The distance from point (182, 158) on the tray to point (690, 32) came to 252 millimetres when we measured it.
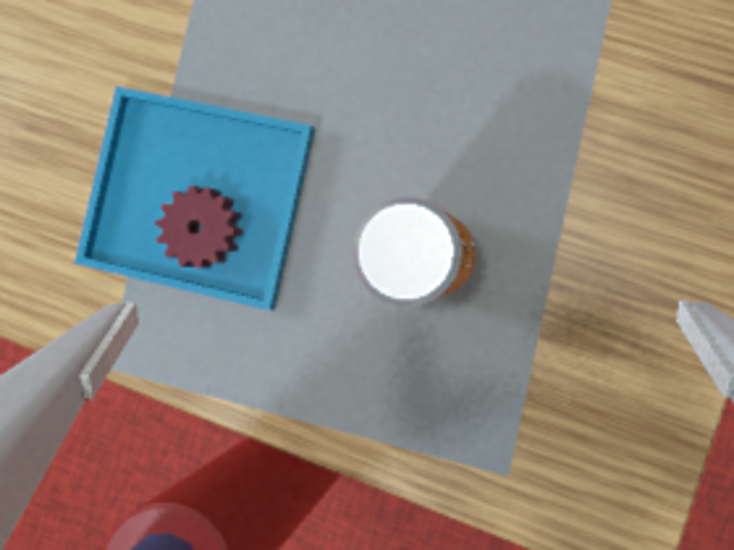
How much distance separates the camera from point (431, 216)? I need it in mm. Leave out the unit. 277
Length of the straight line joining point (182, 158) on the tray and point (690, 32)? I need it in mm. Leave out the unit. 252
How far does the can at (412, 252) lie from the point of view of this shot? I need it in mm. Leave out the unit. 278
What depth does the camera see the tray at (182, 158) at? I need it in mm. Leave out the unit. 397
